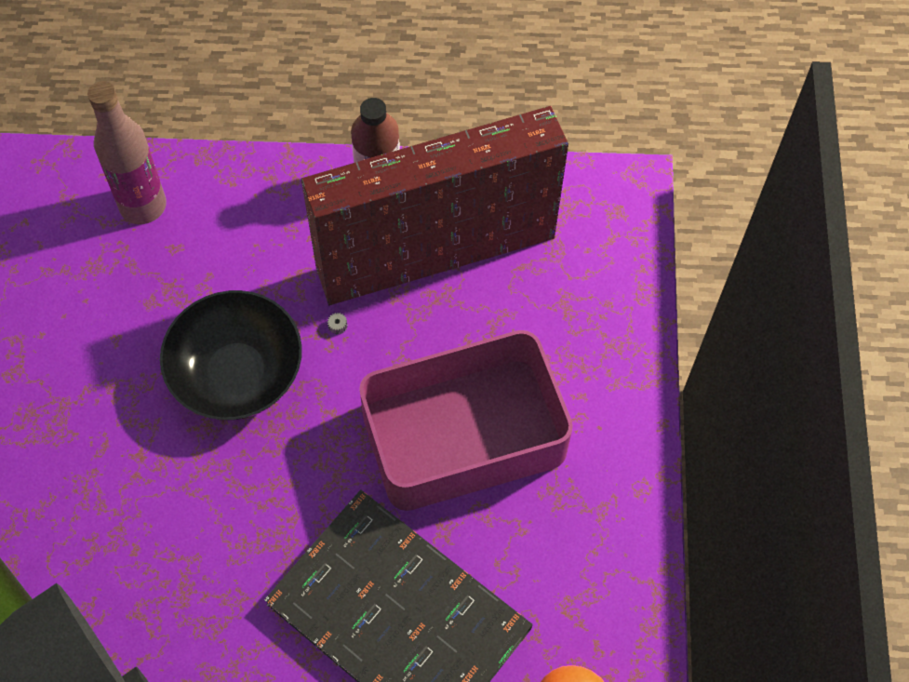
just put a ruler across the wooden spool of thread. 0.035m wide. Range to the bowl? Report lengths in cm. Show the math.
Actual span ≈ 16.0 cm
Endpoints: (181, 404), (279, 306)
Apparent span = √((279 - 181)² + (404 - 306)²) = 139 px
Focal length ≈ 1340 px
Depth = focal length · actual span / apparent span = 1340 · 16.0 / 139 = 154.2 cm
